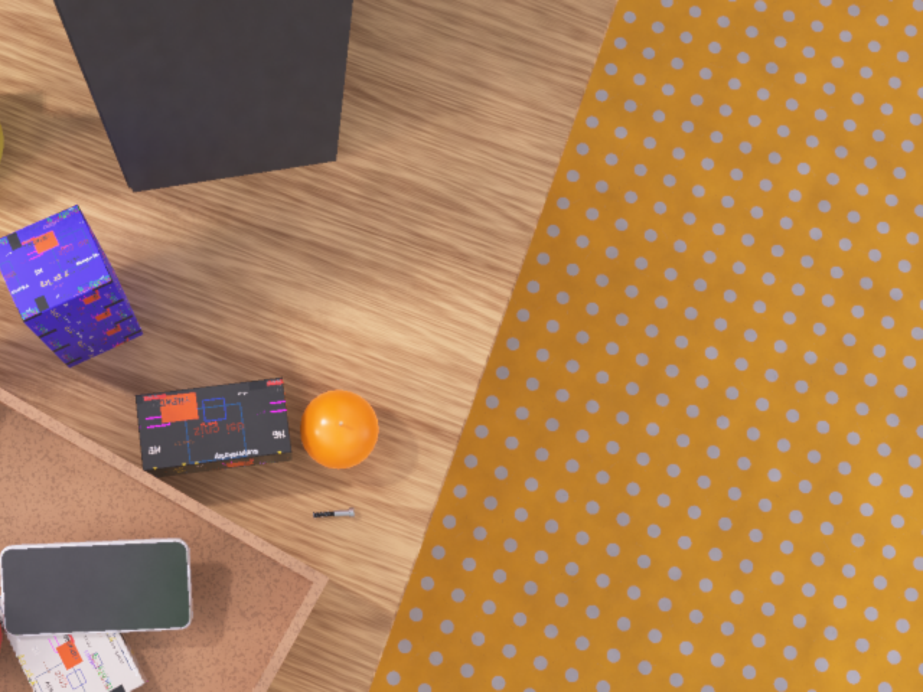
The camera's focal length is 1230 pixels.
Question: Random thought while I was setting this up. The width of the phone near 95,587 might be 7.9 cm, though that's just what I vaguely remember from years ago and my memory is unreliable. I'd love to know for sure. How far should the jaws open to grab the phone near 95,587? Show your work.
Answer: Distance ≈ 104.5 cm
Edge pixels: (94, 541), (98, 632)
Size in pixels = √((98 - 94)² + (632 - 541)²) = 91 px
Actual size = distance · size in pixels / focal length = 104.5 · 91 / 1230 = 7.7 cm
